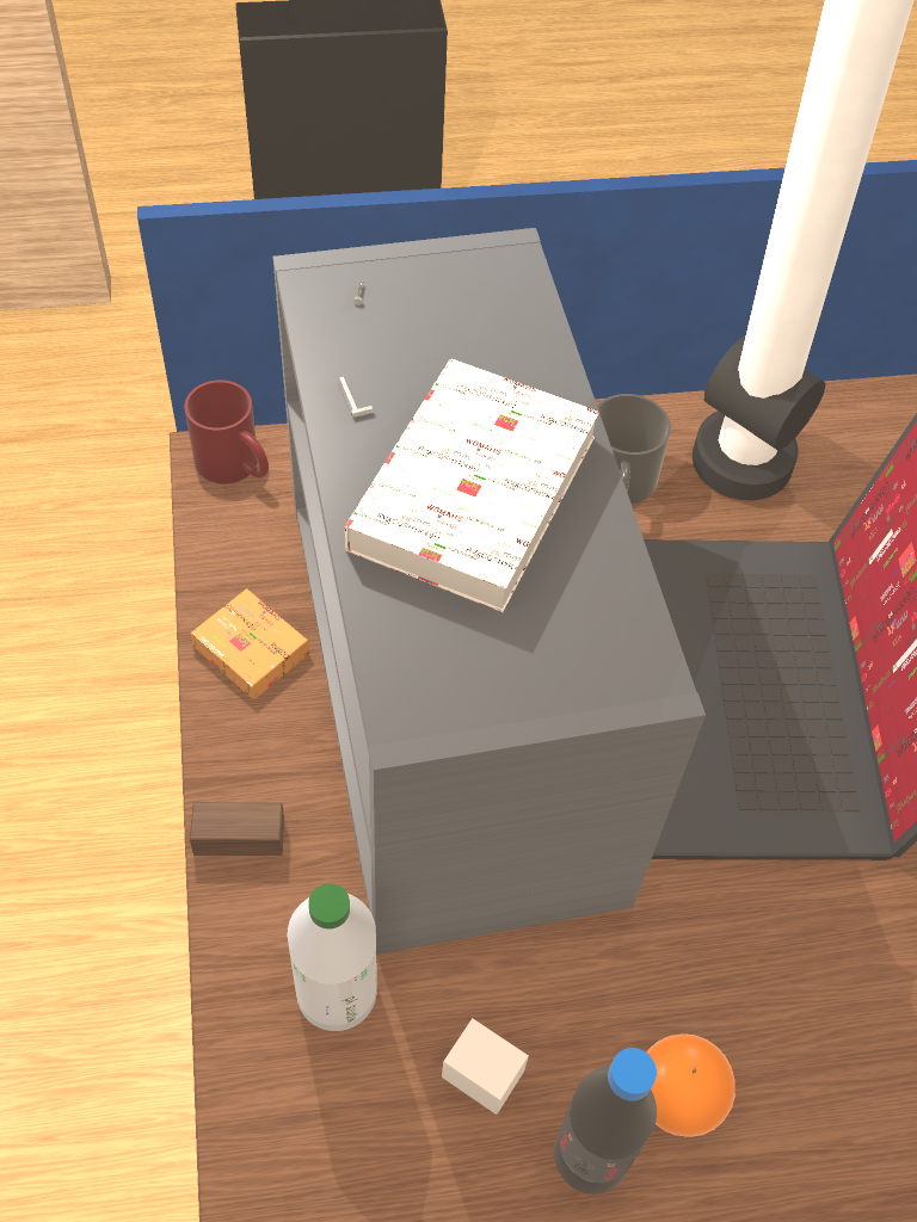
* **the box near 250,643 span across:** 9.1 centimeters
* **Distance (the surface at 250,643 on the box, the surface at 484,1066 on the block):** 45.6 centimeters
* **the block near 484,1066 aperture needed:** 5.6 centimeters
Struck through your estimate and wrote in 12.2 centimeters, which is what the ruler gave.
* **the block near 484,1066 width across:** 12.2 centimeters
